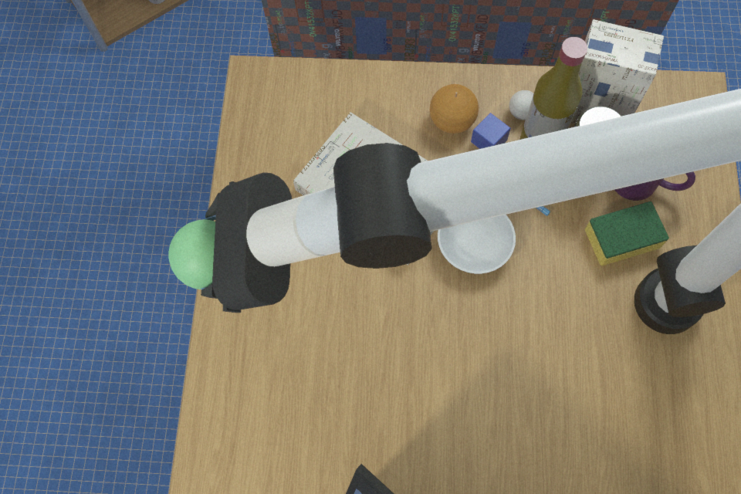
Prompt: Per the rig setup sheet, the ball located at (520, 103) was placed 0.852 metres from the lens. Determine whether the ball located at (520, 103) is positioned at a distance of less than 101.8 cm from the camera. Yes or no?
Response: yes

